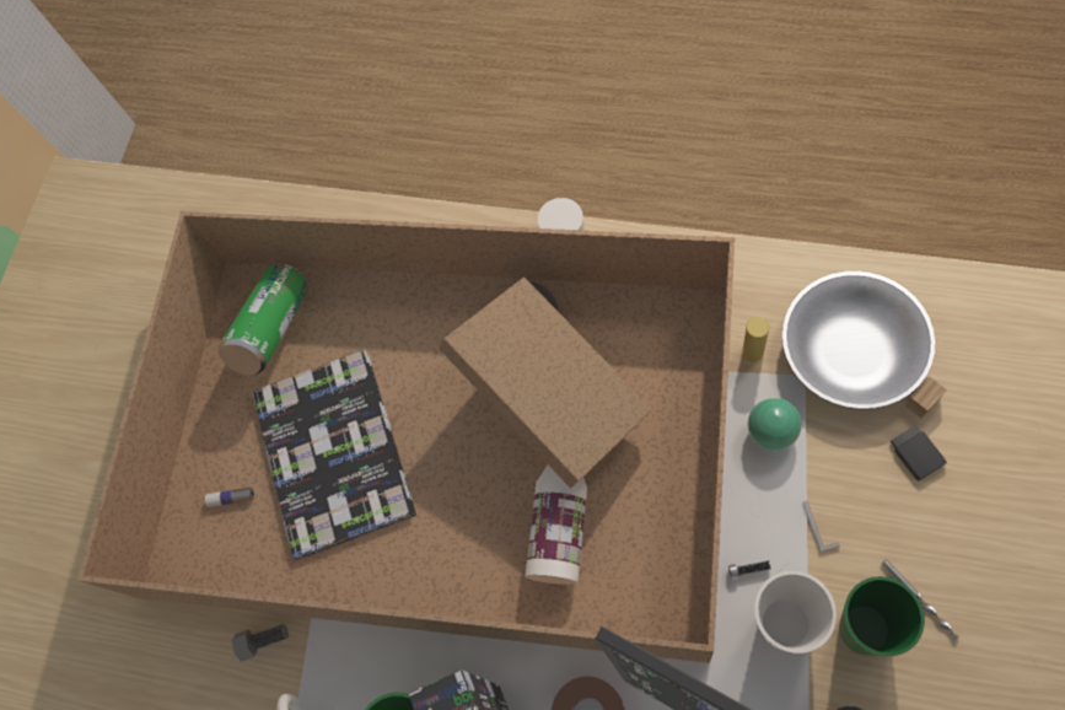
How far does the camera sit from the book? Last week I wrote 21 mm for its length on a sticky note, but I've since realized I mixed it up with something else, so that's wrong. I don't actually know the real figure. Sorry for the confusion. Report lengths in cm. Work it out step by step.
Actual span: about 19.7 cm
Edges: (305, 371), (355, 537)
Span in pixels = sqrt((355 - 305)^2 + (537 - 371)^2) = 173 px
Focal length: about 1030 px
Depth = focal length * actual span / span in pixels = 1030 * 19.7 / 173 = 117.3 cm
